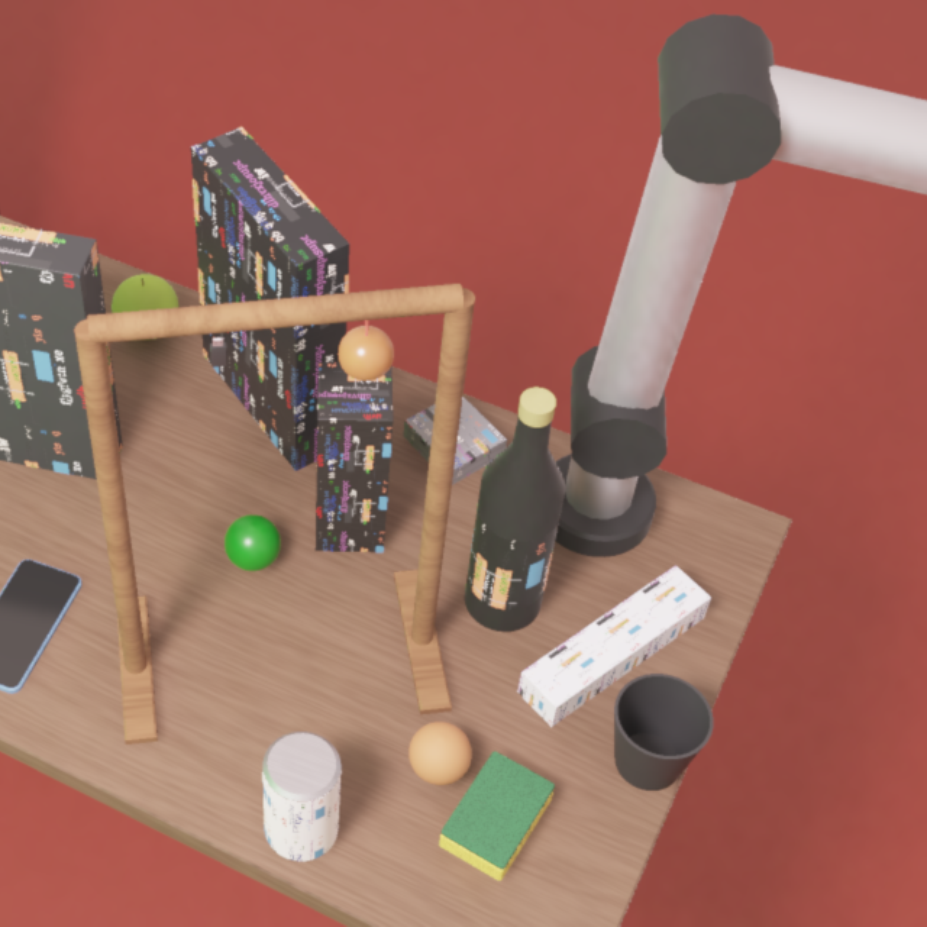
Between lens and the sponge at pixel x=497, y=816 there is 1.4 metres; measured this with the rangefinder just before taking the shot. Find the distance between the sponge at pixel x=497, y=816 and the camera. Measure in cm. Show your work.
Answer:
Distance ≈ 140.0 cm (from the question)
So the depth is 140.0 cm.
